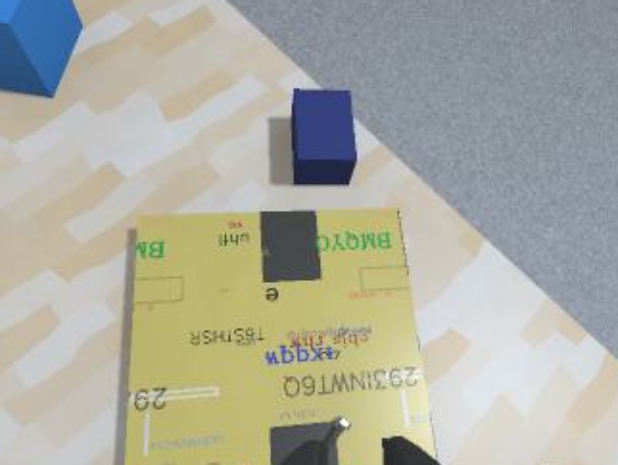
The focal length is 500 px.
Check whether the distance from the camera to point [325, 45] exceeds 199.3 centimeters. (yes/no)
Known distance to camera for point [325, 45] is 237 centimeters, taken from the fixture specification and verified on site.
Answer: yes
